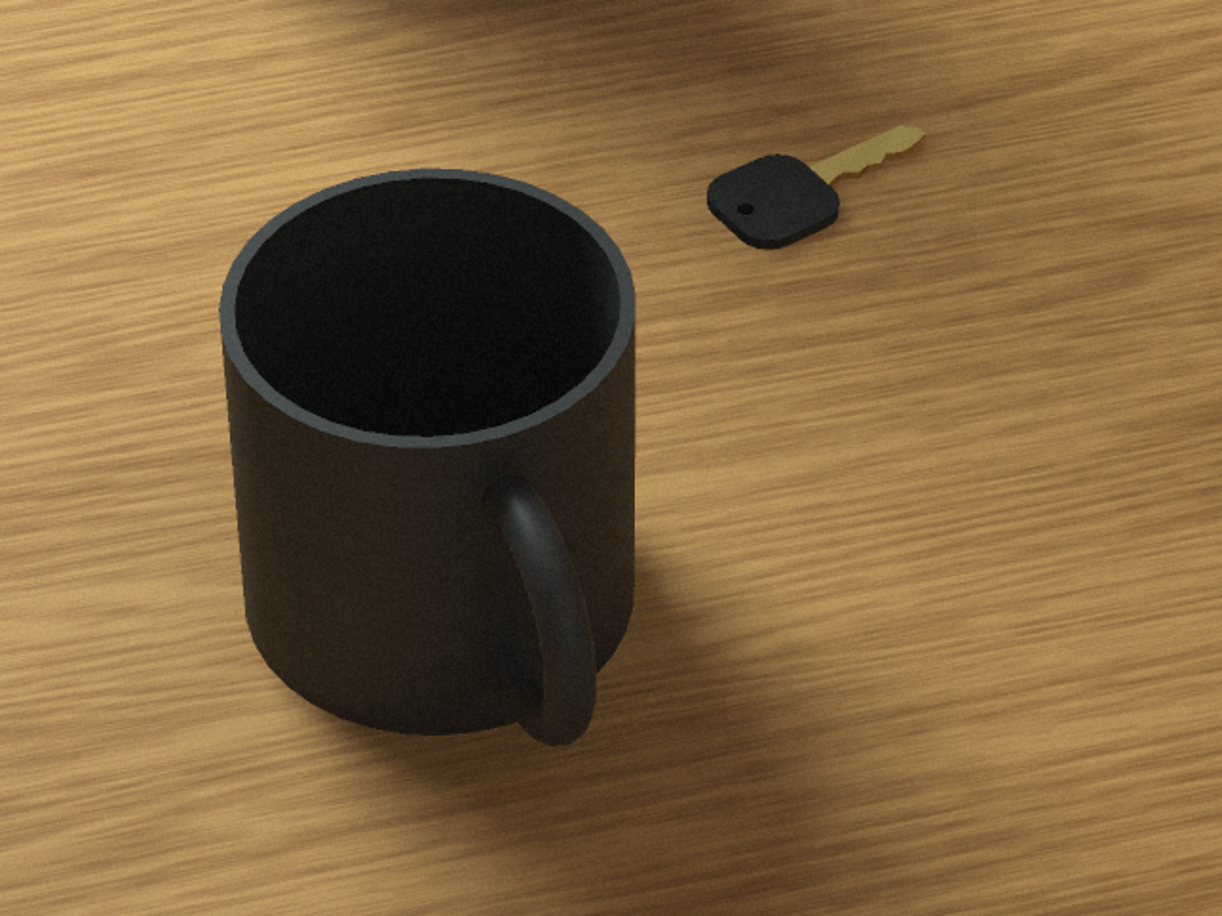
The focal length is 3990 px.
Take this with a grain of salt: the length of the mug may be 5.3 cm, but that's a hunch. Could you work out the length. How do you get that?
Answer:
Distance ≈ 80.3 cm
Edge pixels: (427, 170), (427, 734)
Span in the image = 734 - 170 = 564 px
Actual span = distance * span in the image / focal length = 80.3 * 564 / 3990 = 11.4 cm
